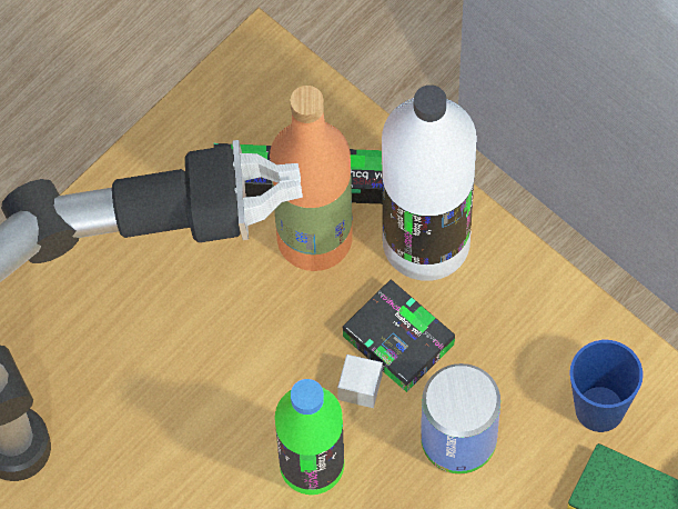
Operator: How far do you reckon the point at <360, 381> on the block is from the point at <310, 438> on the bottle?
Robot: Approximately 15 cm
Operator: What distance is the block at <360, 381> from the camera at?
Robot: Approximately 284 cm
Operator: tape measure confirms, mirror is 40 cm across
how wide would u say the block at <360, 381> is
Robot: Approximately 4 cm
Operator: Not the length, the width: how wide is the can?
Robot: Approximately 7 cm
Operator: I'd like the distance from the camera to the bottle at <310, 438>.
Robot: Approximately 270 cm
